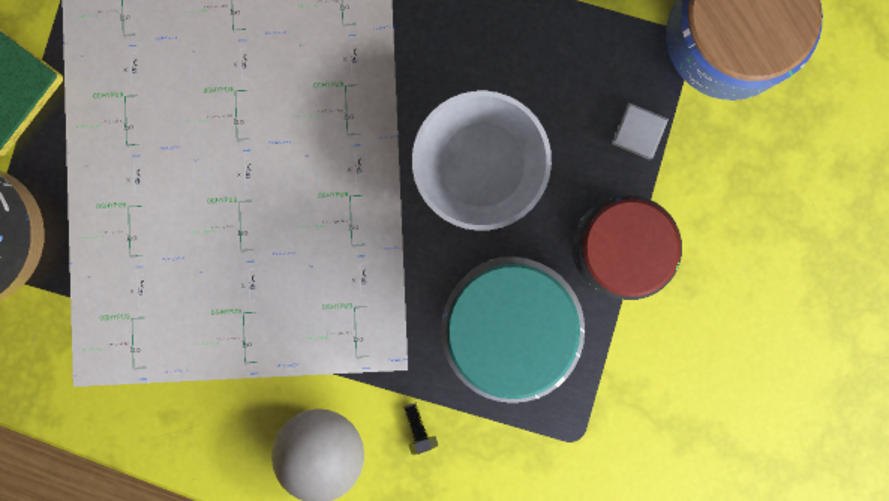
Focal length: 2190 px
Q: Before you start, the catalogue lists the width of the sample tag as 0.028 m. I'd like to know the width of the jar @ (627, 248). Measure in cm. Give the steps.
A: Distance ~ 125.7 cm
Edges: (571, 247), (681, 247)
Size in pixels = 681 - 571 = 110 px
Physical size = distance * size in pixels / focal length = 125.7 * 110 / 2190 = 6.3 cm
